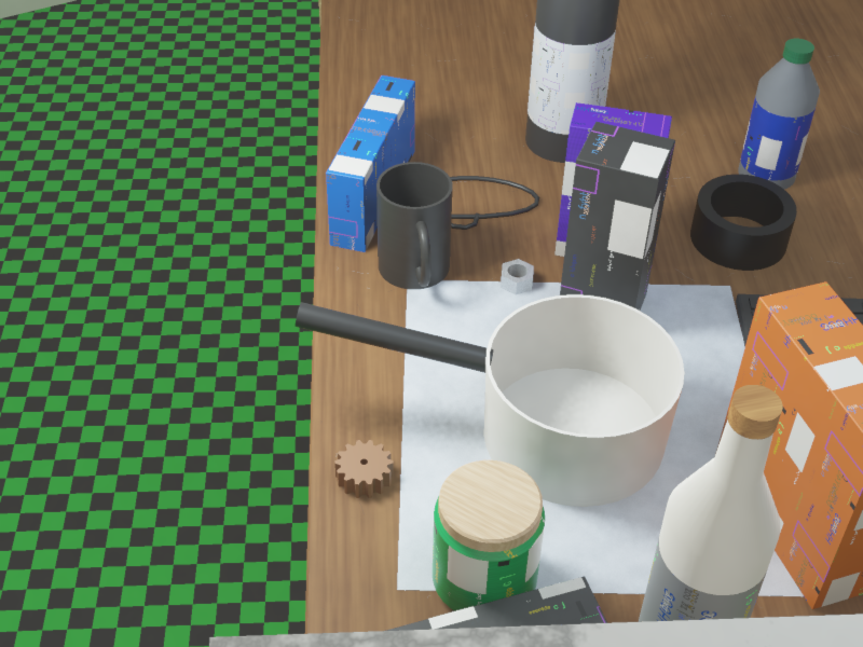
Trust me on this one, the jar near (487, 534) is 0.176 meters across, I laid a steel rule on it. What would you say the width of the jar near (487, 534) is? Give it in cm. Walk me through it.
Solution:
Physical size ≈ 17.6 cm (as stated)
So the width is 17.6 cm.
